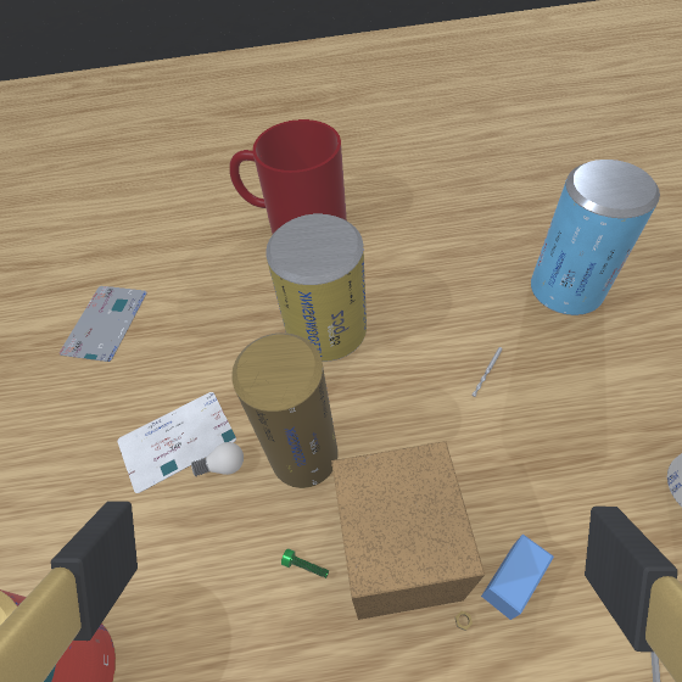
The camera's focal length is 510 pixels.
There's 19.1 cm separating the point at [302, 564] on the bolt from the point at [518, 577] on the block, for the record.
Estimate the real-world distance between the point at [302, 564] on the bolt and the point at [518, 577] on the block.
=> 19.1 cm
